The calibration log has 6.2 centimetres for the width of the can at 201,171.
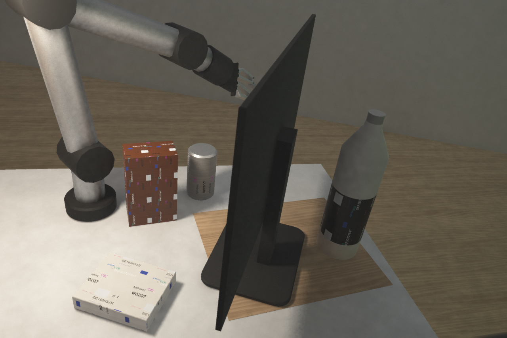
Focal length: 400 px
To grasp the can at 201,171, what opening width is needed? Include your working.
True span ≈ 6.2 cm (your figure)
So the width is 6.2 cm.
